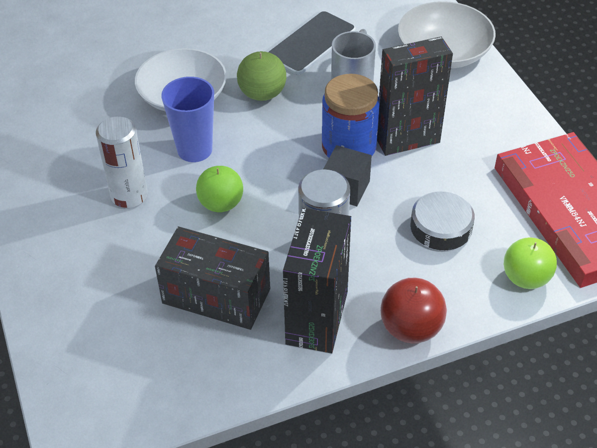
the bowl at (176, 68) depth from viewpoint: 1.54 metres.
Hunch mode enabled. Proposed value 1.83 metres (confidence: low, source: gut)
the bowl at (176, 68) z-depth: 1.54 metres.
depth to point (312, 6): 1.67 metres.
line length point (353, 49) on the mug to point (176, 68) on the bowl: 0.28 metres.
